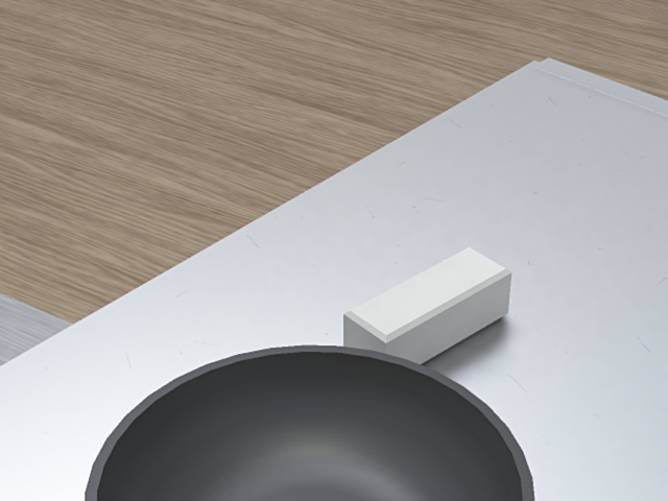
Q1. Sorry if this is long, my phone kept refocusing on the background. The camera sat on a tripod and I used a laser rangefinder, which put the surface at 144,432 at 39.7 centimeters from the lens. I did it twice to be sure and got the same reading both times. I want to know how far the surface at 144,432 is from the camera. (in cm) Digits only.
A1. 39.7

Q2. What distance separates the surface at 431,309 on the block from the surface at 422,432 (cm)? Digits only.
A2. 5.6

